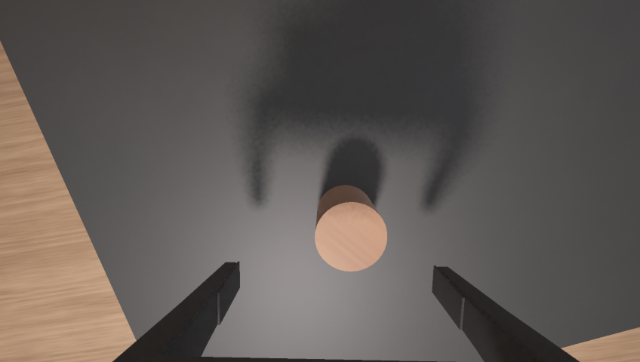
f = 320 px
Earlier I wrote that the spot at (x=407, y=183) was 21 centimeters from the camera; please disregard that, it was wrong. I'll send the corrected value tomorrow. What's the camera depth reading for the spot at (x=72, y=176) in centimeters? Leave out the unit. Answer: 21
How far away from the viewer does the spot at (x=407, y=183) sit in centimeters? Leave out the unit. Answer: 20.8
